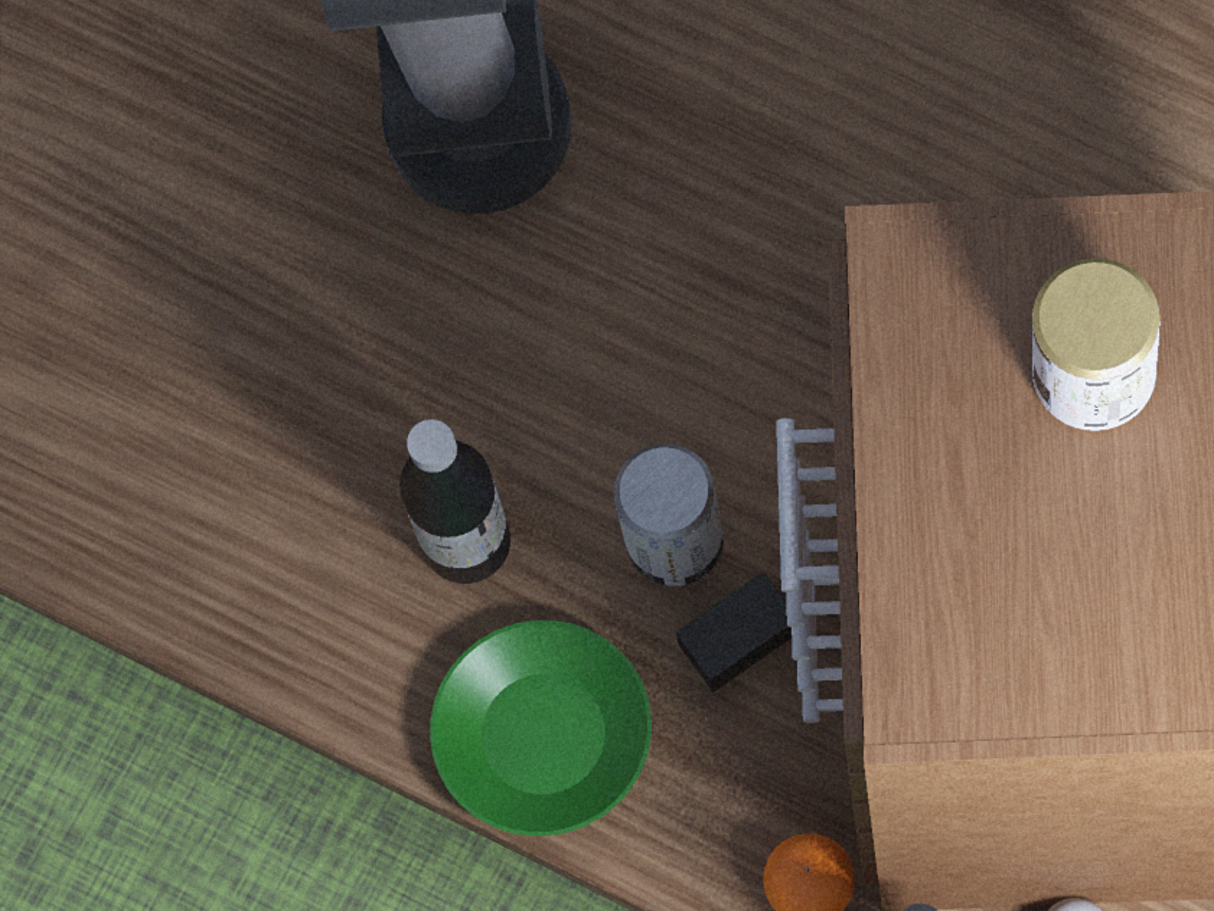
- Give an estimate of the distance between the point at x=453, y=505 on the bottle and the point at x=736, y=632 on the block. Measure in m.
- 0.22 metres
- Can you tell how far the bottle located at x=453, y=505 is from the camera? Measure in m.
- 3.51 metres
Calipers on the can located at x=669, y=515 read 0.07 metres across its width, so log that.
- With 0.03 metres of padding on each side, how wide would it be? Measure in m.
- 0.13 metres
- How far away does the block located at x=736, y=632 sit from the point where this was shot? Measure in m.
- 3.96 metres
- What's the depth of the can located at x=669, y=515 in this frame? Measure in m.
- 3.88 metres
